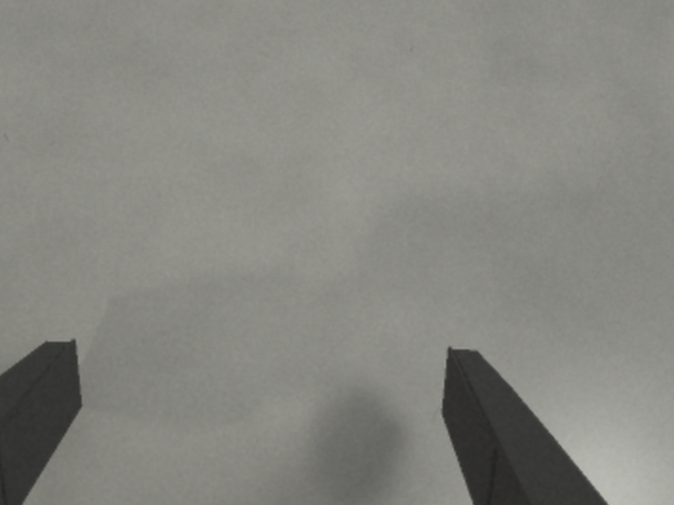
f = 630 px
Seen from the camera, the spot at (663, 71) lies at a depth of 0.203 m.
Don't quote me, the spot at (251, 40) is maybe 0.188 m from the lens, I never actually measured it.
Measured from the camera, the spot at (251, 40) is 0.178 m away.
